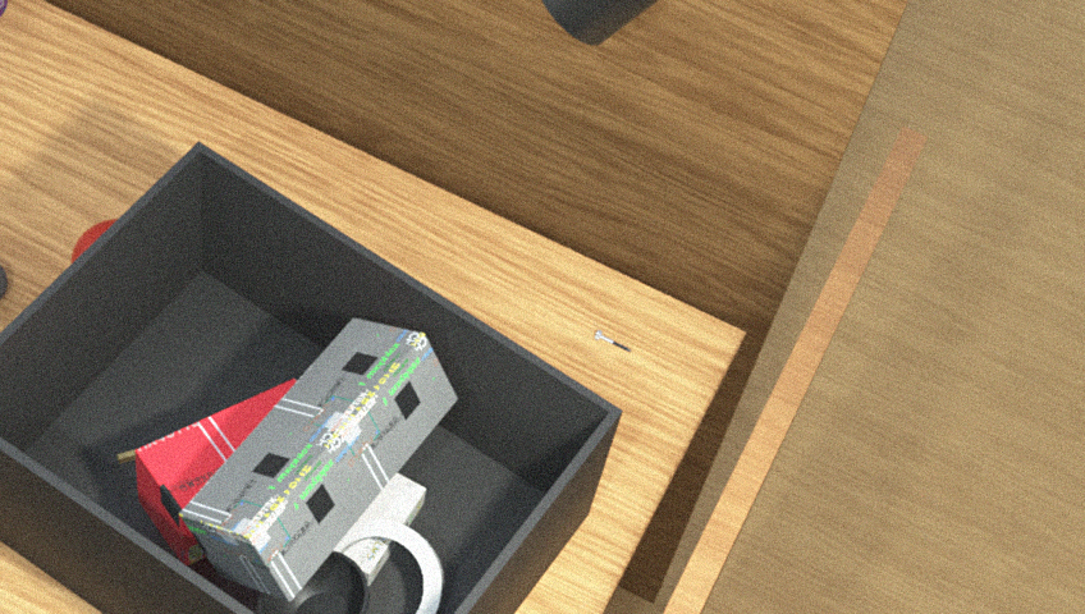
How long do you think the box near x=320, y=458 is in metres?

0.23 m

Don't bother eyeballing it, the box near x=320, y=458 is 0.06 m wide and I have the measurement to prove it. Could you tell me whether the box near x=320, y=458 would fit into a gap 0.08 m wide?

yes

